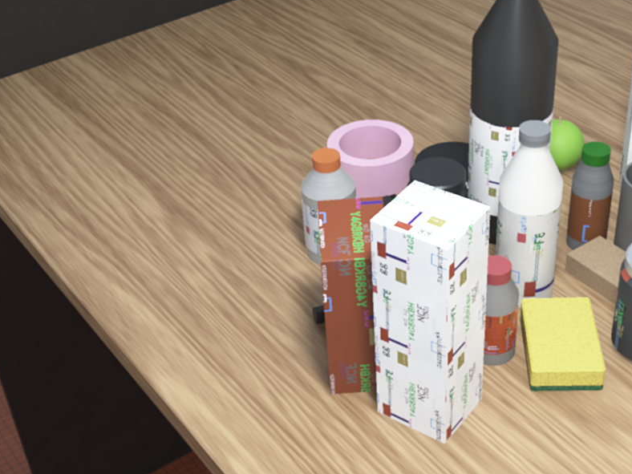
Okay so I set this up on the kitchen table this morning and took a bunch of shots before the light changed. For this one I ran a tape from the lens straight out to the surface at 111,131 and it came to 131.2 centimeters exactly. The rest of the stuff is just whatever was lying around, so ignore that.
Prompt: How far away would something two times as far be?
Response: That would be 262.4 centimeters.

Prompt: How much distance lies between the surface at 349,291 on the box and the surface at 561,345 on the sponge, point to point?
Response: 20.1 centimeters

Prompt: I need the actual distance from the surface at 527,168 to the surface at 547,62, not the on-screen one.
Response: Straight line: 10.9 centimeters.

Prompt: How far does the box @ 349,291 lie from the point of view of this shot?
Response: It's 87.2 centimeters away.

